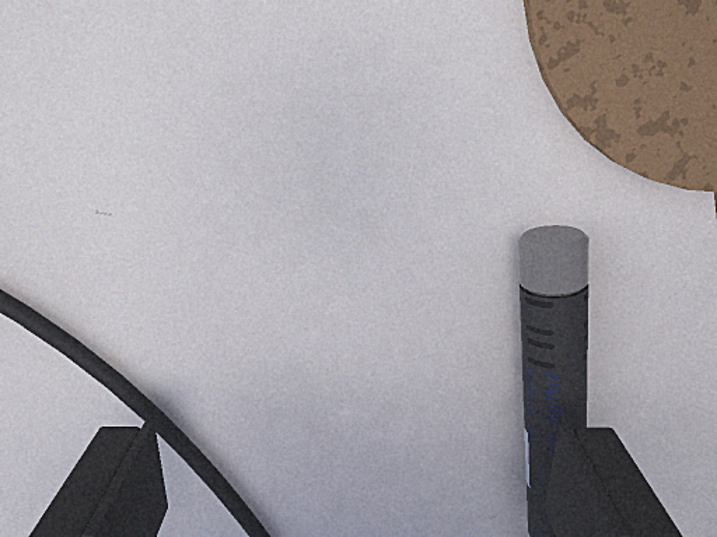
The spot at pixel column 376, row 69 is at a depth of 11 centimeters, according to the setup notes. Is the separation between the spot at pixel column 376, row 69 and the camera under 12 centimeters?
yep
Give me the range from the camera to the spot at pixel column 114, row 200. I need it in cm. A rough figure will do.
12 centimeters
